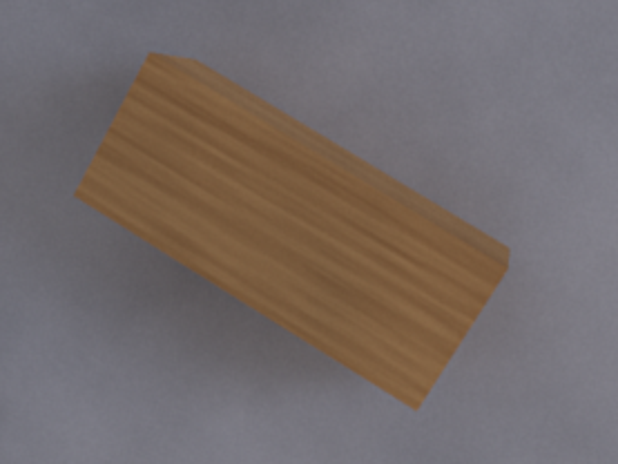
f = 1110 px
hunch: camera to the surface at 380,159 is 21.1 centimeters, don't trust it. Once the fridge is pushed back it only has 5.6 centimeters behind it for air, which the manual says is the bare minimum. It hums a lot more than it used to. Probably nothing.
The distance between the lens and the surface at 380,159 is 24.6 centimeters.
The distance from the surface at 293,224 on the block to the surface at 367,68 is 4.6 centimeters.
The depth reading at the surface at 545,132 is 23.9 centimeters.
